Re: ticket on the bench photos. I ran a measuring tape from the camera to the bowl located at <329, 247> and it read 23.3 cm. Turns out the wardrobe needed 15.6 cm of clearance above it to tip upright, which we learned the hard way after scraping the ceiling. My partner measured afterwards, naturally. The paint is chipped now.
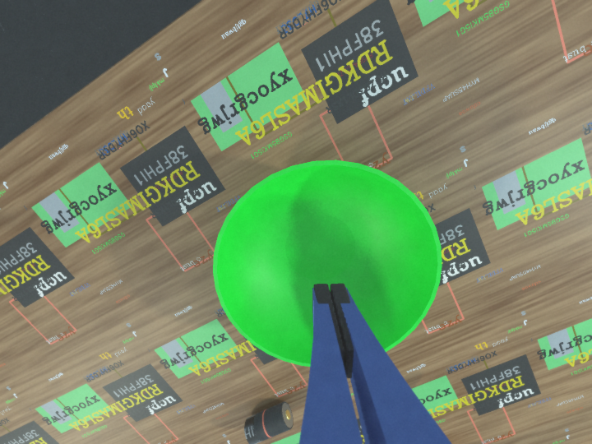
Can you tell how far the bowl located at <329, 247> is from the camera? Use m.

0.233 m.

